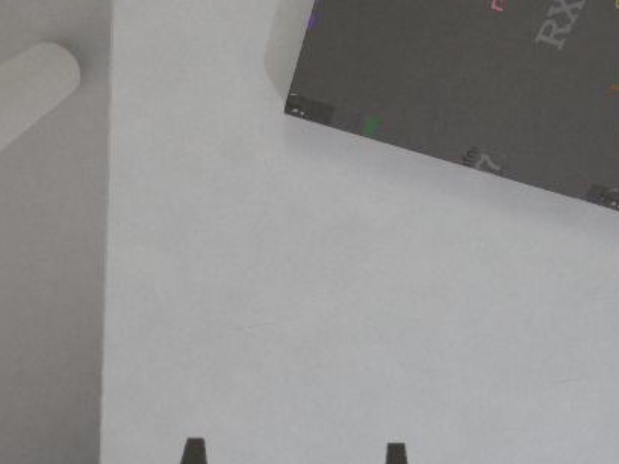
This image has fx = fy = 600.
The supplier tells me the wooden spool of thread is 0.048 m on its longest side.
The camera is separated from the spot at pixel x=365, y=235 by 0.32 m.
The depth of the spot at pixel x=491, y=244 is 0.32 m.
